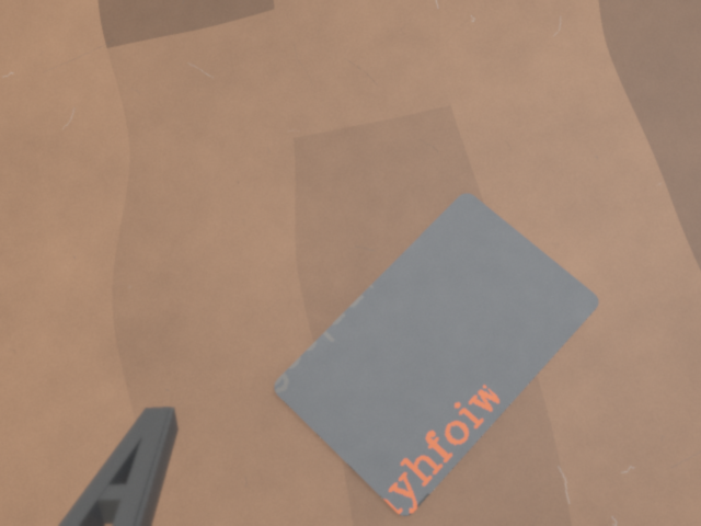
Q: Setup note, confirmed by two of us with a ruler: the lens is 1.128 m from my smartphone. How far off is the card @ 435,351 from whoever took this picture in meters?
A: 0.24
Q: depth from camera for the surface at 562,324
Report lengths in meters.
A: 0.239
